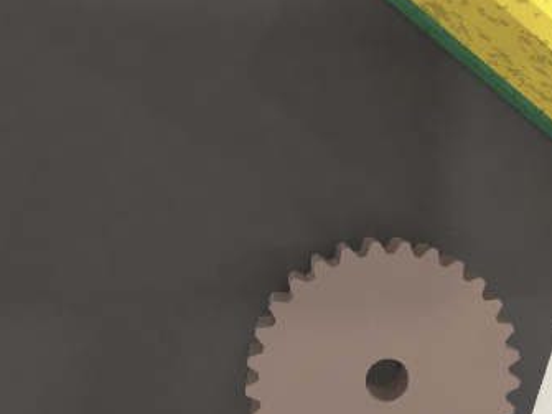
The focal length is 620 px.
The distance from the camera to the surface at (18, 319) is 103 mm.
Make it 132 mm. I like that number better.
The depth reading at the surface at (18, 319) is 103 mm.
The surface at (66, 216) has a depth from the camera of 102 mm.
